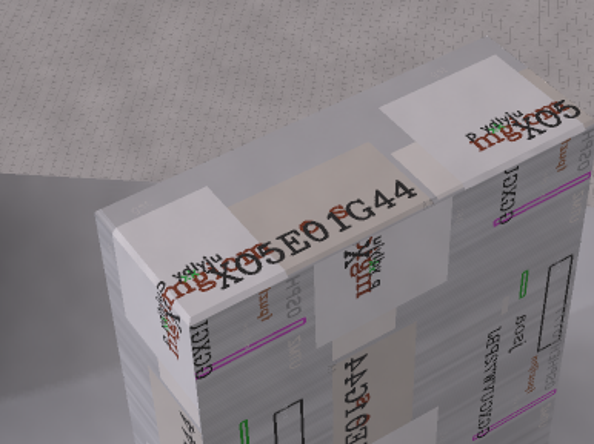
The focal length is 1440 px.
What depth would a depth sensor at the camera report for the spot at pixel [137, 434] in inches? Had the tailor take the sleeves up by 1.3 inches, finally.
The z-distance from the camera to the spot at pixel [137, 434] is 10 inches.
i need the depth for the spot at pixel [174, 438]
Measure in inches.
The depth of the spot at pixel [174, 438] is 9.2 inches.
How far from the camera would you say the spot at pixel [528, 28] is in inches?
In camera coordinates, the spot at pixel [528, 28] has a depth of 62.3 inches.
